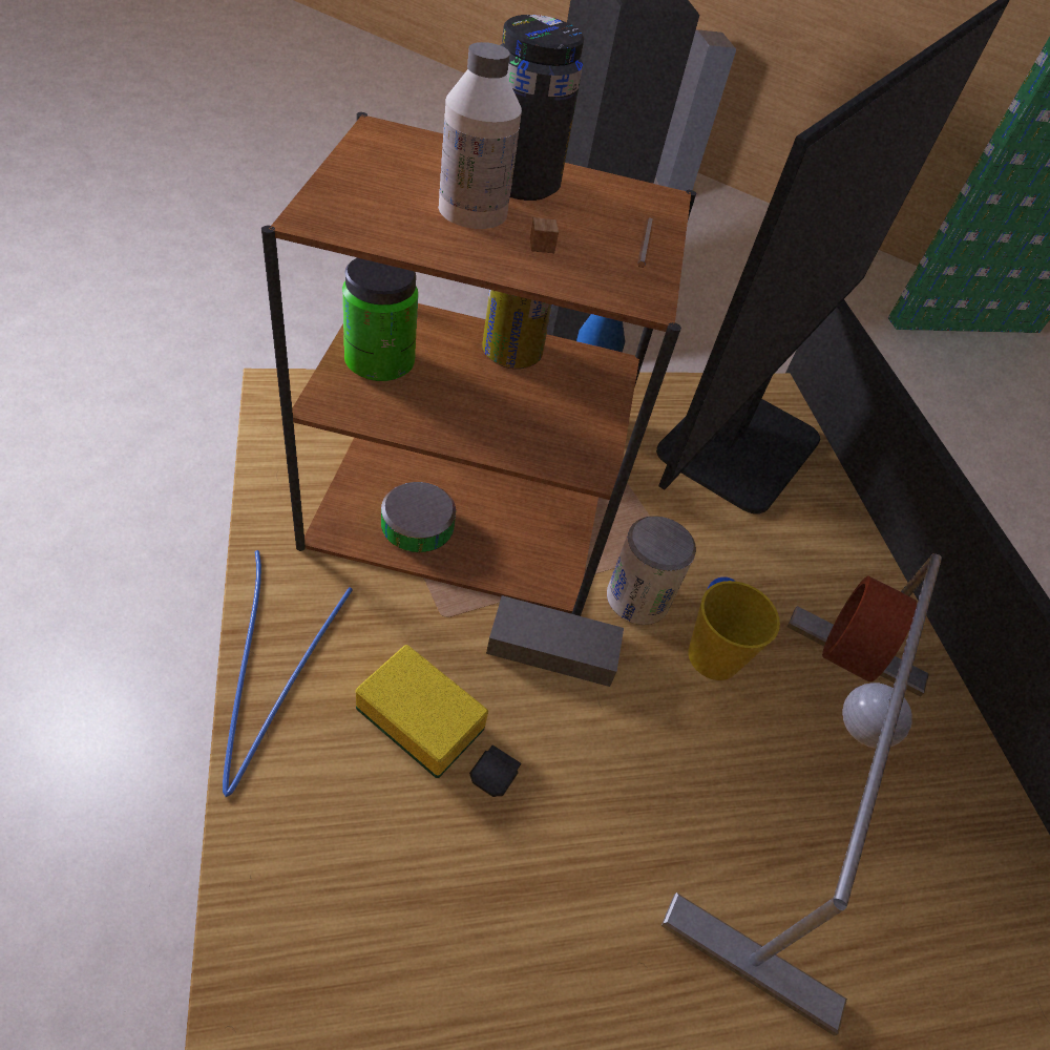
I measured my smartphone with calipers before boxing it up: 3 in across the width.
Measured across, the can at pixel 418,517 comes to 3 in.
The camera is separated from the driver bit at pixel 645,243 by 27 in.
